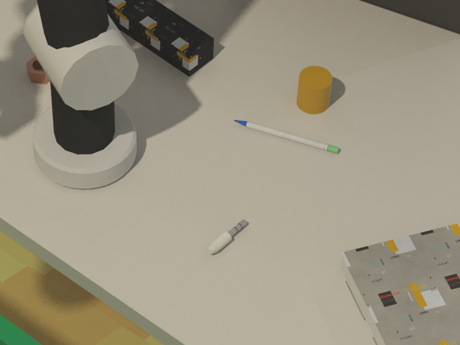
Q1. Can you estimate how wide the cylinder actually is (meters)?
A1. 0.04 metres

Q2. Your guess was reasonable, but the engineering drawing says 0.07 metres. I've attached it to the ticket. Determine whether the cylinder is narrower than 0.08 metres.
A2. Yes

